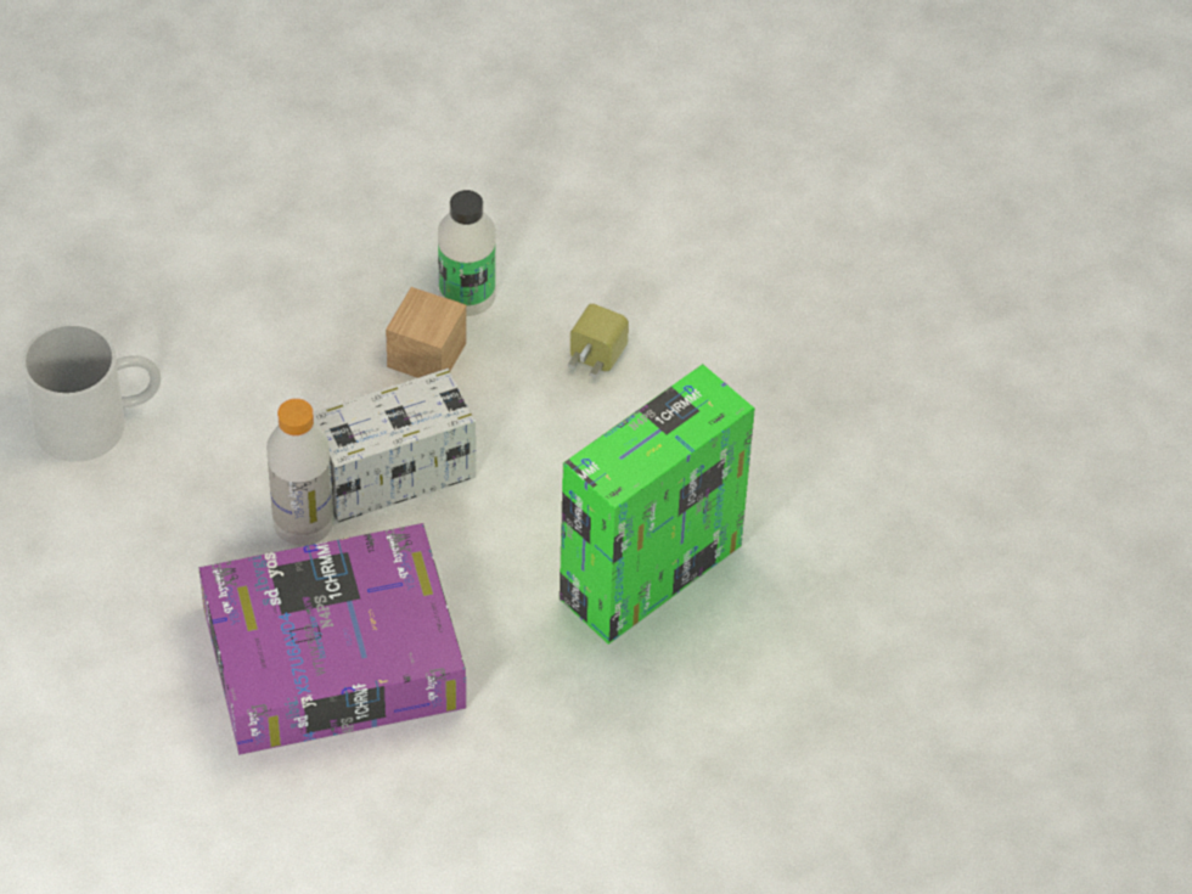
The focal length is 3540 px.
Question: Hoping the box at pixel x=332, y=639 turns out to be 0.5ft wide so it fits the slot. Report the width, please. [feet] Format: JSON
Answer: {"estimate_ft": 0.6}

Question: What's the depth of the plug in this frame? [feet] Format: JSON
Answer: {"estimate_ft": 10.3}

